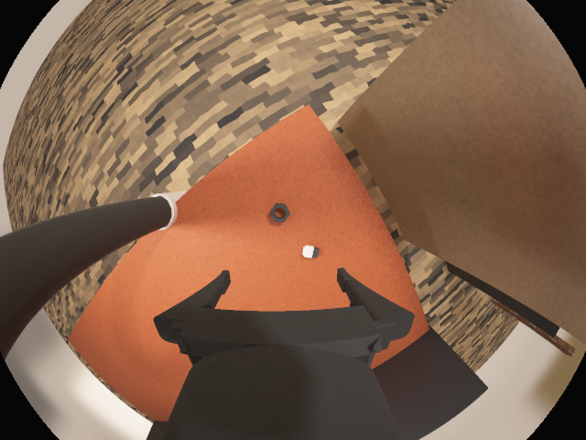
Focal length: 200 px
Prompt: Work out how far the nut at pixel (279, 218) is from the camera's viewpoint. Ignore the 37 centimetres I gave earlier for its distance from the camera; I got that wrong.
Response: 43 centimetres

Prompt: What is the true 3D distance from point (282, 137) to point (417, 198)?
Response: 69 centimetres

